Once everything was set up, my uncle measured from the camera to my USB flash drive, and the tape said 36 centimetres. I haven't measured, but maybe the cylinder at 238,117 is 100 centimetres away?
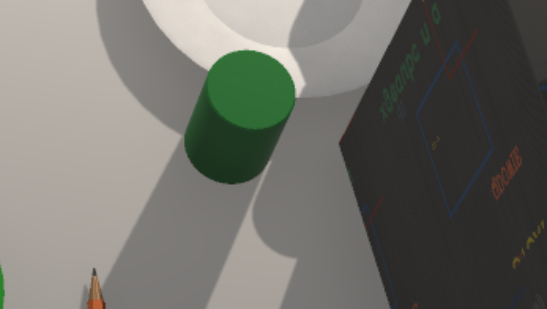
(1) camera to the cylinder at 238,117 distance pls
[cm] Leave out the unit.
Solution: 124.8
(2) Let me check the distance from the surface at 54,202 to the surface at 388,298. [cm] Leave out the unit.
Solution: 16.6
